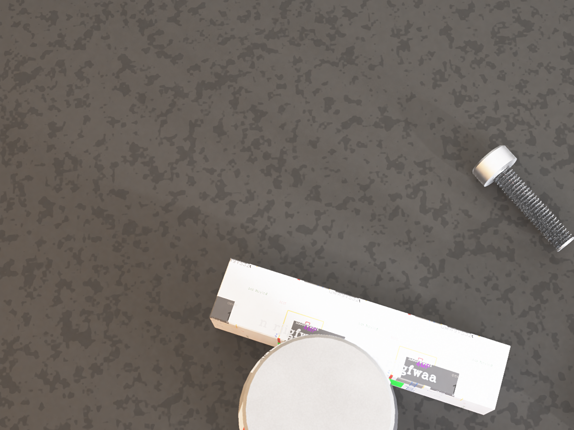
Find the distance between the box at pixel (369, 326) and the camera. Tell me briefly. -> 56.4 centimeters.
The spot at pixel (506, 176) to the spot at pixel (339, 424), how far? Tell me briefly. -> roughly 25.7 centimeters
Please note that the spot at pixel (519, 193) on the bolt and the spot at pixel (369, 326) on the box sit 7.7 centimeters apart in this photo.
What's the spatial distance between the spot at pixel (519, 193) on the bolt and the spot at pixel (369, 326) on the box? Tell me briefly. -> Straight line: 7.7 centimeters.
